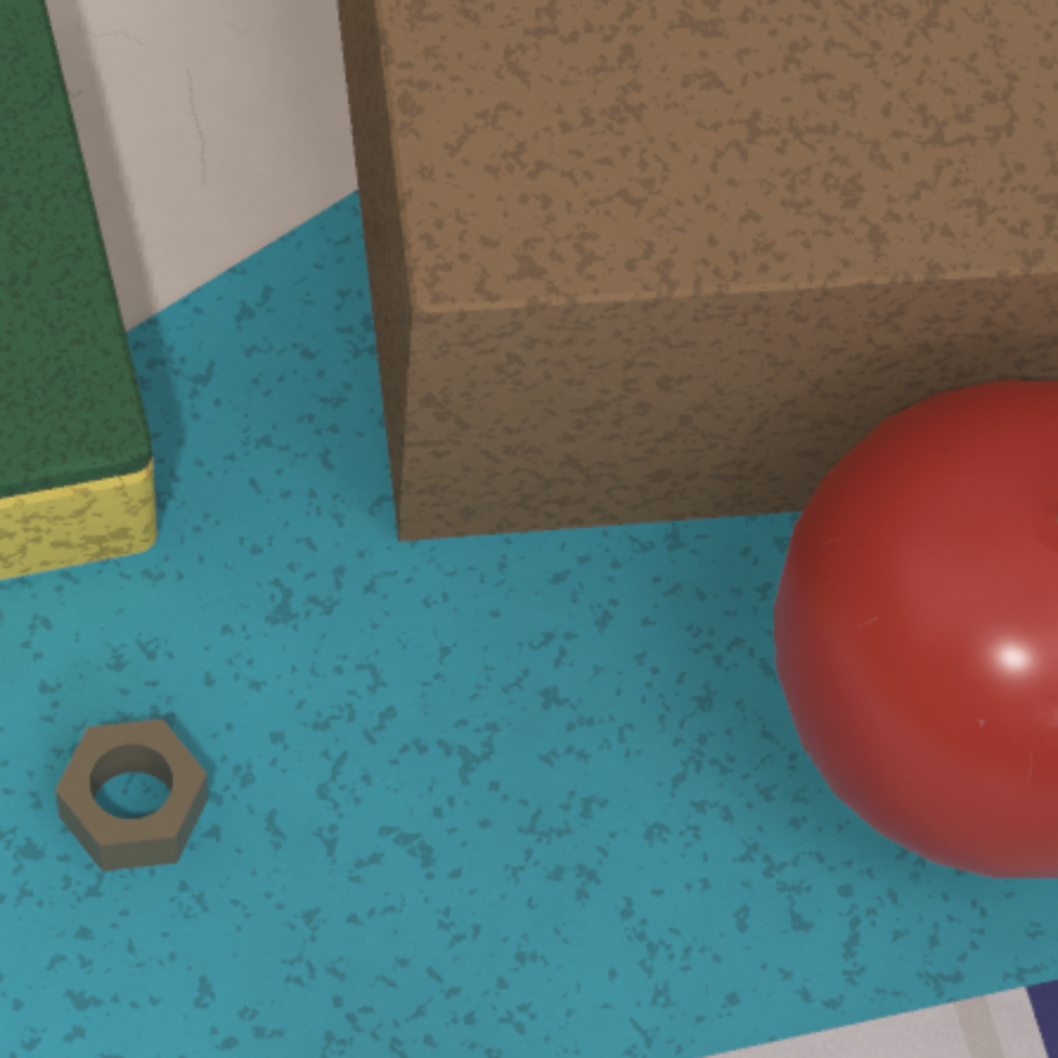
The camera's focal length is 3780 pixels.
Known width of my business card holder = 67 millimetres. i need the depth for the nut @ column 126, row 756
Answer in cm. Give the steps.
Real size ≈ 2.2 cm
Endpoints: (56, 803), (207, 786)
Apparent size = √((207 − 56)² + (803 − 786)²) = 152 px
Distance from the camera = focal length × real size / apparent size = 3780 × 2.2 / 152 = 54.7 cm
